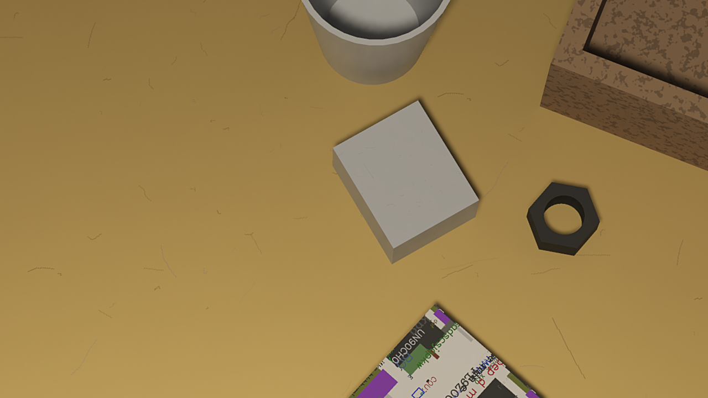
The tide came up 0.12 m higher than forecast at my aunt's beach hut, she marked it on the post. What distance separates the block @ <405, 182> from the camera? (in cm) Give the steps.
True size ≈ 5.5 cm
Edge pixels: (359, 209), (450, 154)
Size in pixels = √((450 − 359)² + (209 − 154)²) = 106 px
Focal length ≈ 2920 px
Depth = focal length × true size ÷ size in pixels = 2920 × 5.5 ÷ 106 = 151.5 cm
